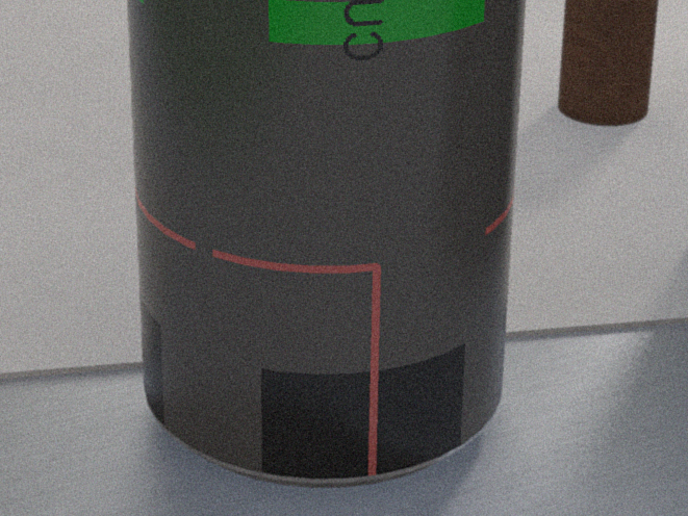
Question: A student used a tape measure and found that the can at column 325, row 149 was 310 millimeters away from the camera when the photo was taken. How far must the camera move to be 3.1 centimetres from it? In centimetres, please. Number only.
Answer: 27.9

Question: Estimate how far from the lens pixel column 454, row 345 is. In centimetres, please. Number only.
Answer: 34

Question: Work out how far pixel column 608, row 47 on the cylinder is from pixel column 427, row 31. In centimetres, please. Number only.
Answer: 19.8

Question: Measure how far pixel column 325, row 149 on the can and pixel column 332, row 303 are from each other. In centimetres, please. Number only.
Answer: 3.1

